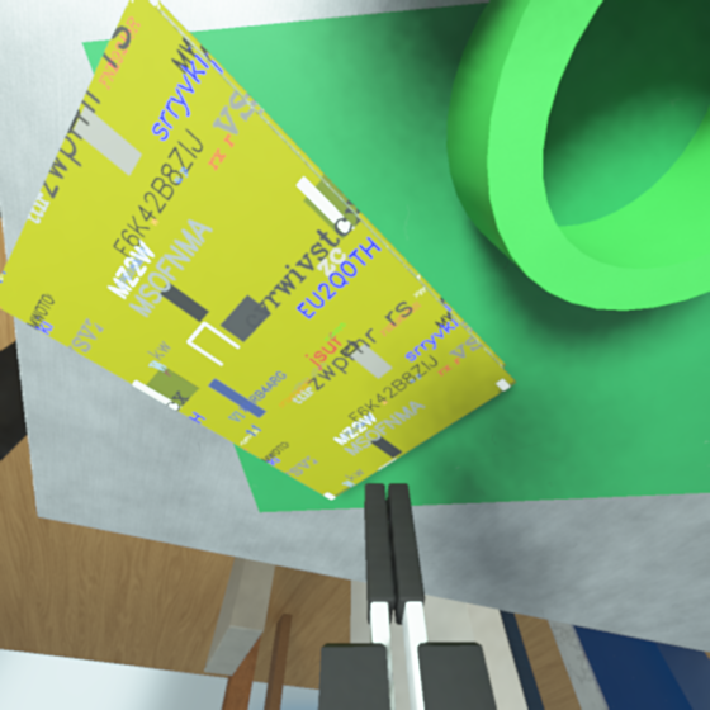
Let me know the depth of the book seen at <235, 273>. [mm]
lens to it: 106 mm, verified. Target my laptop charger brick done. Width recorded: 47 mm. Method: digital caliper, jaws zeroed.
106 mm.
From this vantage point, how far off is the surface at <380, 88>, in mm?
91 mm.
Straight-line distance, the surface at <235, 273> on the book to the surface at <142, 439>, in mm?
103 mm.
